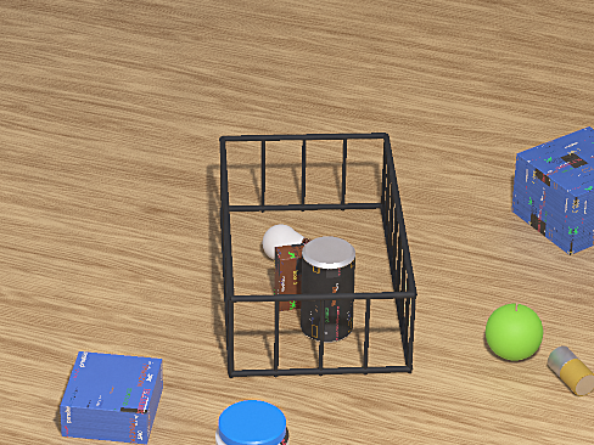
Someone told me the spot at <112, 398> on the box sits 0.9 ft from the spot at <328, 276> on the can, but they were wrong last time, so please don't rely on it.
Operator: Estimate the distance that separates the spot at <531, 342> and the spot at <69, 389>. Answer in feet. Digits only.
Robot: 1.9
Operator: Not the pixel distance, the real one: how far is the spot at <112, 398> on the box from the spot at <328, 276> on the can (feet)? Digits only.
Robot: 1
